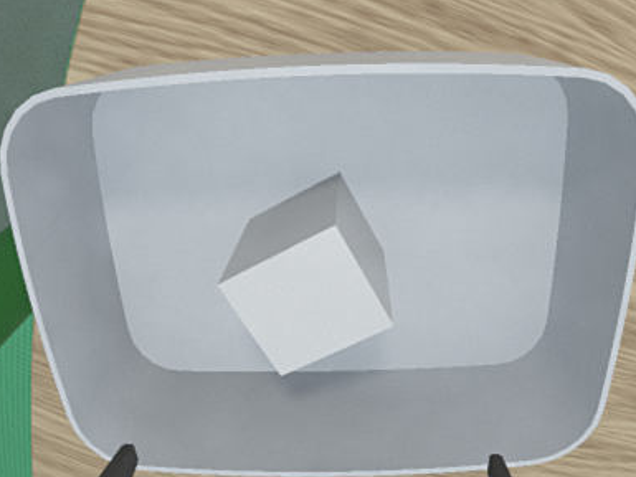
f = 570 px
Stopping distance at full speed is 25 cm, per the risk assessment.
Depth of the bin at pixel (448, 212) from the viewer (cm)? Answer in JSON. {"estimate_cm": 27}
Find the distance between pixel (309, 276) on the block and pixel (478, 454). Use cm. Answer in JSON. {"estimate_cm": 12}
